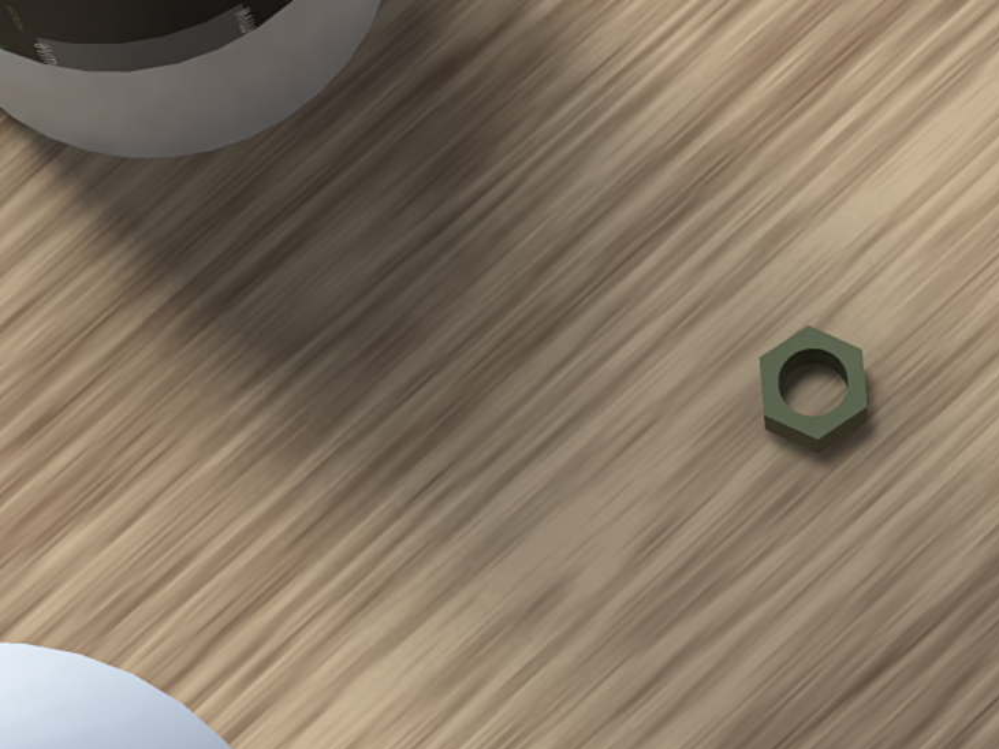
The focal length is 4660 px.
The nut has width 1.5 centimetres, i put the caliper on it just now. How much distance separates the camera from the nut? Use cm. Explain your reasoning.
Real size ≈ 1.5 cm (given)
Edge pixels: (763, 393), (864, 385)
Apparent size = √((864 - 763)² + (393 - 385)²) = 101 px
Distance = focal length × real size / apparent size = 4660 × 1.5 / 101 = 69.2 cm
